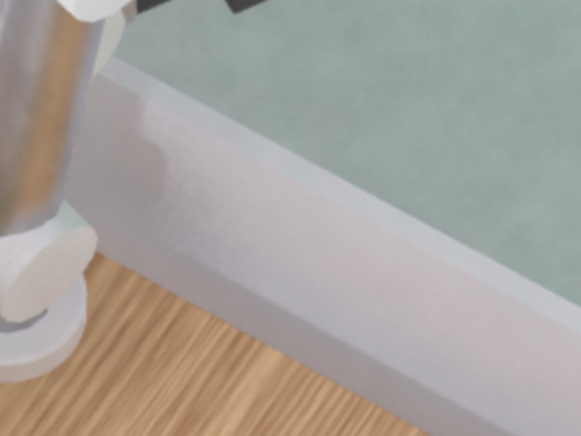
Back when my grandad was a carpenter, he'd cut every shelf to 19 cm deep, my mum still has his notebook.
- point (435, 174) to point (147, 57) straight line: 32 cm
